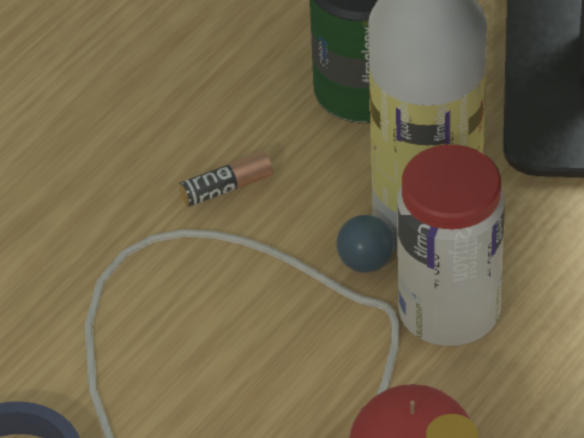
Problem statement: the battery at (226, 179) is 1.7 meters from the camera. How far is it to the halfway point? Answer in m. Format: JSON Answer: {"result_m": 0.85}
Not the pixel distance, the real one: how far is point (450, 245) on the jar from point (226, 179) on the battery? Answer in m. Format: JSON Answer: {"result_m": 0.22}
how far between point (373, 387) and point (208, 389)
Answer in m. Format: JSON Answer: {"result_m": 0.11}
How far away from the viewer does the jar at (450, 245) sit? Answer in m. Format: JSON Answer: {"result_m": 1.53}
